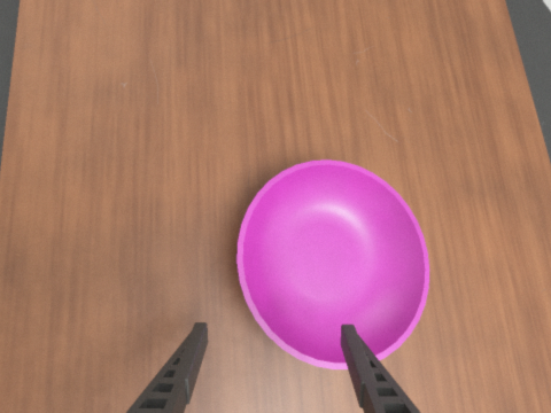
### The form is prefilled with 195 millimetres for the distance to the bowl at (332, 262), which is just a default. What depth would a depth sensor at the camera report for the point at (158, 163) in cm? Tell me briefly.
Looks like 20.5cm.

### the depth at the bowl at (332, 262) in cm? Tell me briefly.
Roughly 21.6cm.

